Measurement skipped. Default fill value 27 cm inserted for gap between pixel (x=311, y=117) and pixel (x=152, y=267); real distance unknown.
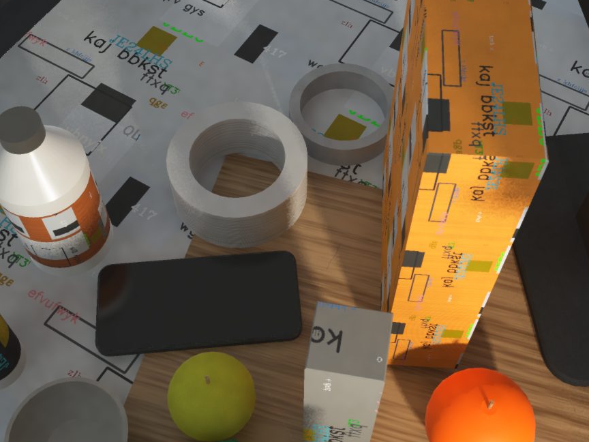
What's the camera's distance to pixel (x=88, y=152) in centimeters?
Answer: 72.7
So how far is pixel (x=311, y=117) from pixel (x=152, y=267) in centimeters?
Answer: 19.9
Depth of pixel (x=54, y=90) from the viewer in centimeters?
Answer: 76.2
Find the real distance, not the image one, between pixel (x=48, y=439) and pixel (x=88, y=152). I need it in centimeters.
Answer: 24.9
